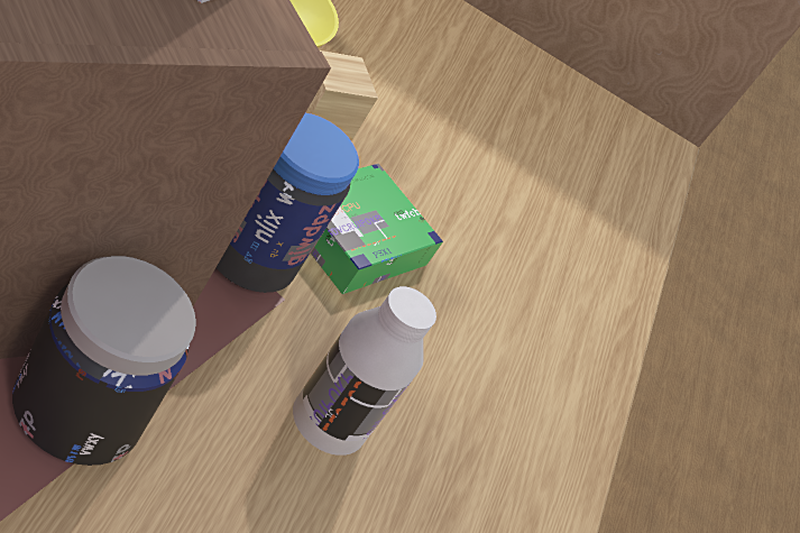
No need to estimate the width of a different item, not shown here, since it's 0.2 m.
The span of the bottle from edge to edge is 0.048 m.
